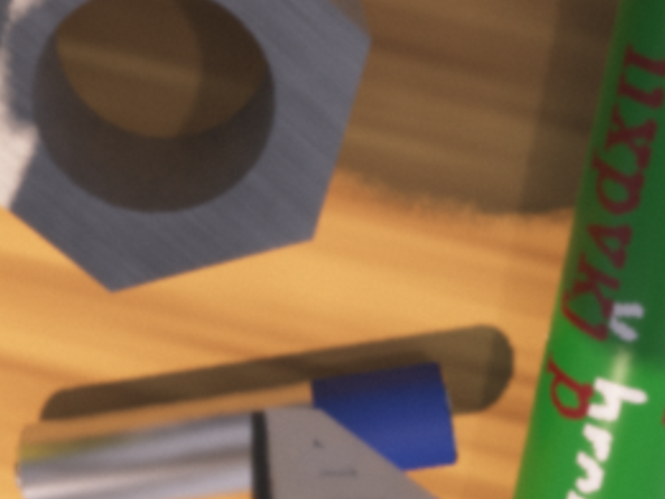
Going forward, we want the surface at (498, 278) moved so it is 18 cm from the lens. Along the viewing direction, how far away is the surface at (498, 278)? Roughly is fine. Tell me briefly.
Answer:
Approximately 14 cm.
